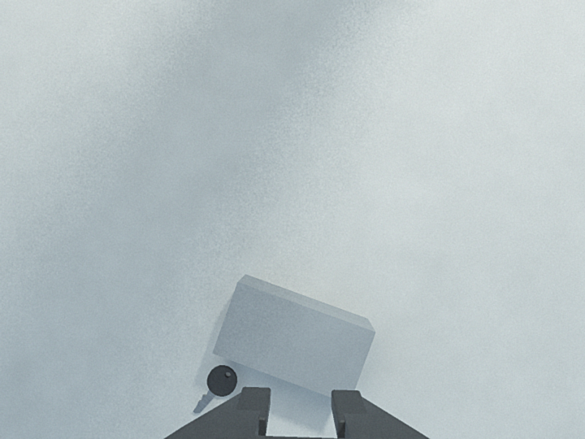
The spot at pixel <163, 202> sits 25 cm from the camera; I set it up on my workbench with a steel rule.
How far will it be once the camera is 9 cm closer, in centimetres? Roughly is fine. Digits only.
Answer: 16
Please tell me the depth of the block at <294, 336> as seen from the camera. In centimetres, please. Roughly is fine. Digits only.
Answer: 22
